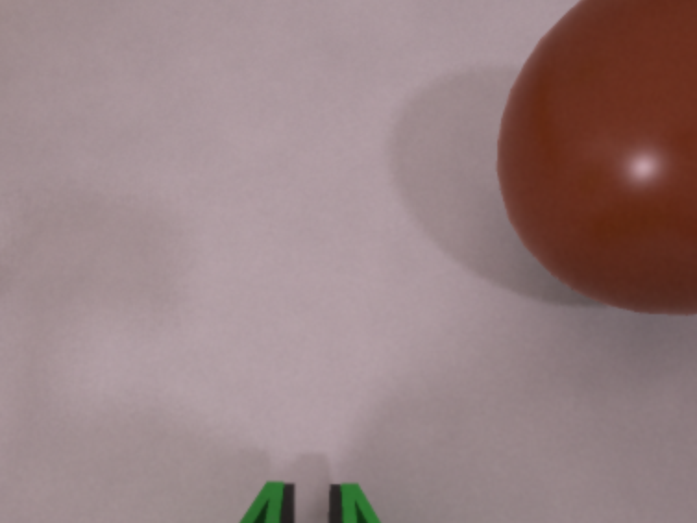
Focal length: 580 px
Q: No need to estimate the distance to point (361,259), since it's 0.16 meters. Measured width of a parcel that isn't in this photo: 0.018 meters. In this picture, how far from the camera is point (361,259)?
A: It's 0.16 meters away.
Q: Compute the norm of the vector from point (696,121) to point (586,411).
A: 0.07 meters
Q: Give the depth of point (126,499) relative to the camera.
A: 0.13 meters.
